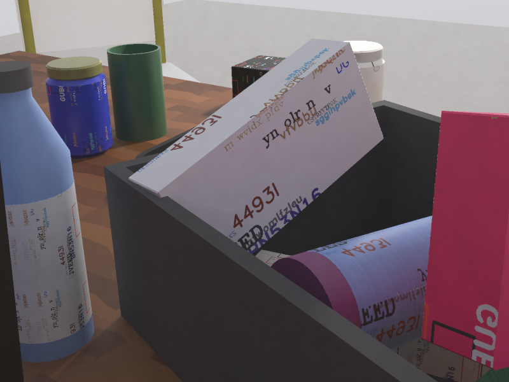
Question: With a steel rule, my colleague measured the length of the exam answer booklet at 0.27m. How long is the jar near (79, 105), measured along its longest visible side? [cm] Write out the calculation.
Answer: Depth ≈ 84.8 cm
Endpoints: (73, 56), (84, 157)
Size in pixels = √((84 - 73)² + (157 - 56)²) = 102 px
Focal length ≈ 720 px
Real size = depth × size in pixels / focal length = 84.8 × 102 / 720 = 12.0 cm
